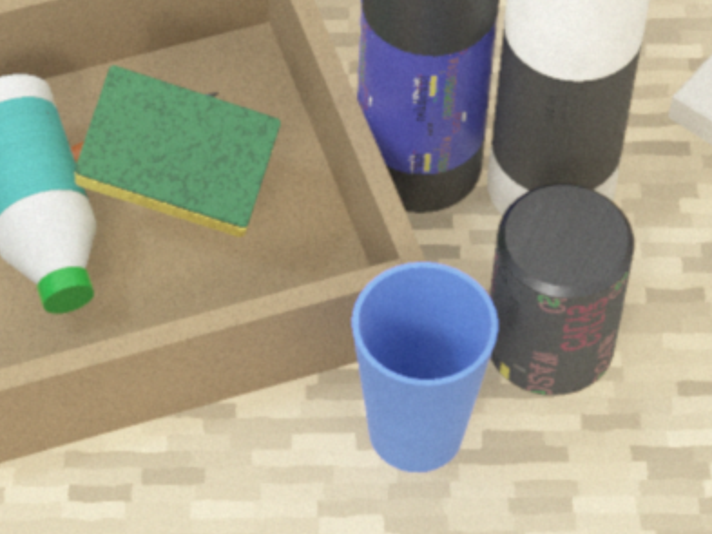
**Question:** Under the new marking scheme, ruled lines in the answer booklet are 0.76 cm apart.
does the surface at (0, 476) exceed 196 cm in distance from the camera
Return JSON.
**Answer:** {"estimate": false}

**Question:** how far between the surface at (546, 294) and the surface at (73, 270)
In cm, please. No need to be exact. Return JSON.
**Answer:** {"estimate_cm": 27}

